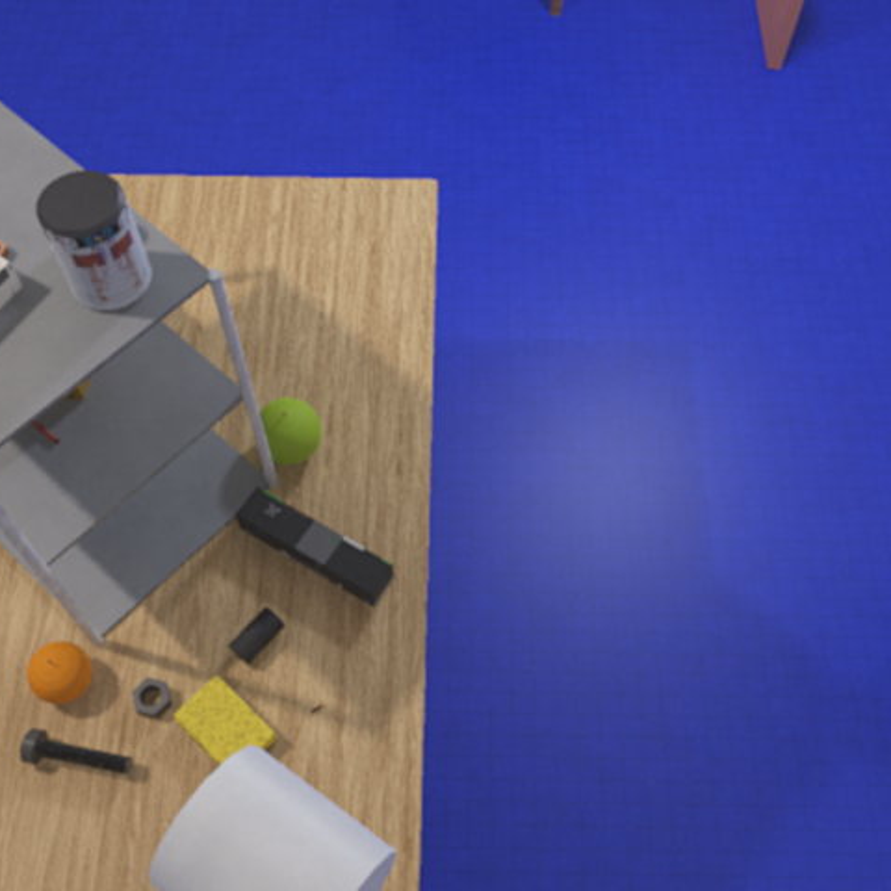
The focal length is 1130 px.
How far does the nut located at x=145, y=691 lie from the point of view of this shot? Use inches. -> Approximately 50.5 inches.
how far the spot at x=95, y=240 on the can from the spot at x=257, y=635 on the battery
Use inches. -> It's about 20.6 inches.
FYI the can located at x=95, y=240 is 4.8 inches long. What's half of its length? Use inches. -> It works out to 2.4 inches.
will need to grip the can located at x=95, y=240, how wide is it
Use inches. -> 2.8 inches wide.
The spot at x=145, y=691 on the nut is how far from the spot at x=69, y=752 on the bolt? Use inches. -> It comes to 4 inches.
